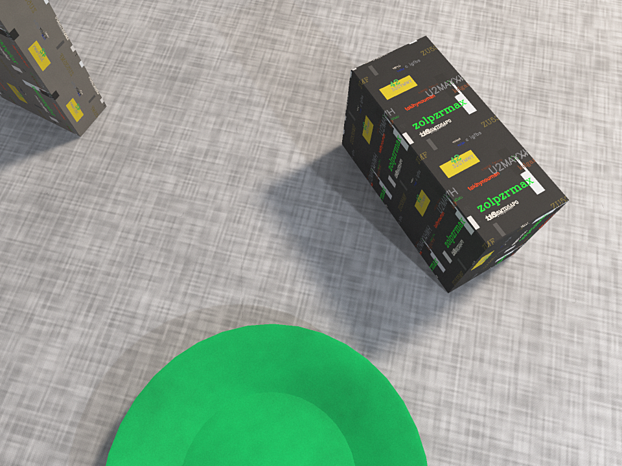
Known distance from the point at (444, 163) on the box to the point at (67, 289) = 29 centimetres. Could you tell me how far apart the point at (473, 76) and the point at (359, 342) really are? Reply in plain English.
27.1 centimetres
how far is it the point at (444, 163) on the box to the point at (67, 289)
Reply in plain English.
I get 29 centimetres.
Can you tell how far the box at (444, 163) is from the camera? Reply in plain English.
That's 33.4 centimetres.
